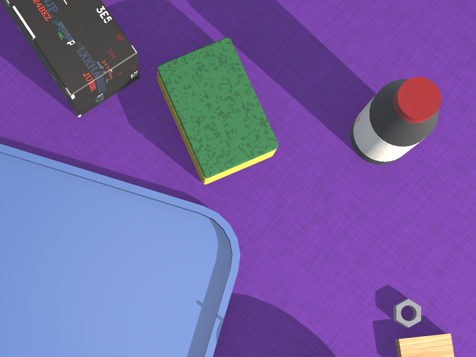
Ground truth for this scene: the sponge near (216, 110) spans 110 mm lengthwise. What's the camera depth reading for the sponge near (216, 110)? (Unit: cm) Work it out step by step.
Actual size: about 11.0 cm (given)
Edge pixels: (191, 51), (242, 168)
Apparent size = sqrt((242 - 191)^2 + (168 - 51)^2) = 128 px
Focal length: about 1000 px
Distance from the camera = focal length * actual size / apparent size = 1000 * 11.0 / 128 = 85.9 cm
